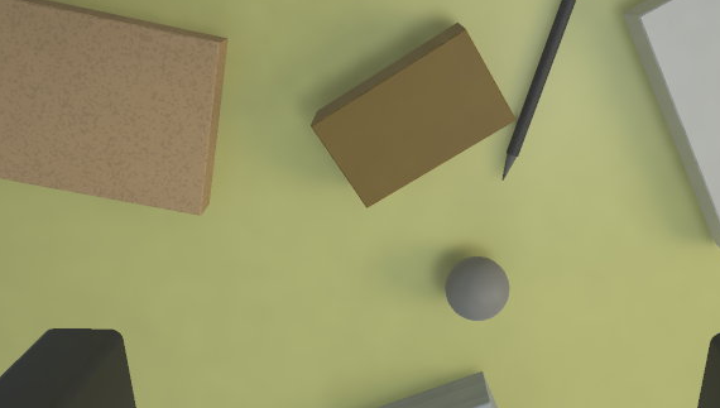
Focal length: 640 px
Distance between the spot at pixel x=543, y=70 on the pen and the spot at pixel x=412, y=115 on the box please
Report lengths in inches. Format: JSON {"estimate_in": 3.3}
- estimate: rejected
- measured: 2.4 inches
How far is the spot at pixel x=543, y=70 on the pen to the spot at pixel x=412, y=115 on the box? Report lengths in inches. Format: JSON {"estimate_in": 2.4}
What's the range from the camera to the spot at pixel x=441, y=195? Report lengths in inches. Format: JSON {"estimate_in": 11.3}
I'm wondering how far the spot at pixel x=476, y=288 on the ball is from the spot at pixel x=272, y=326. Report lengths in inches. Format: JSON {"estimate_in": 4.1}
